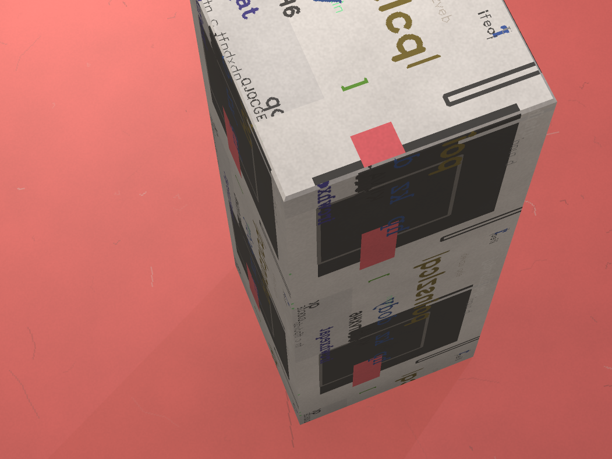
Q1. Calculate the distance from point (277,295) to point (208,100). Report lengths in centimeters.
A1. I get 6.1 cm.

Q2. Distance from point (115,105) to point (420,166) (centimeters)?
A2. I'd say 25.1 cm.

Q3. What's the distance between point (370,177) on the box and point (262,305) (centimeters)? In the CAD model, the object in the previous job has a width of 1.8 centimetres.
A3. Looks like 15.7 cm.

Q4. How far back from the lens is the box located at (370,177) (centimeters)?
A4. About 32.1 cm.

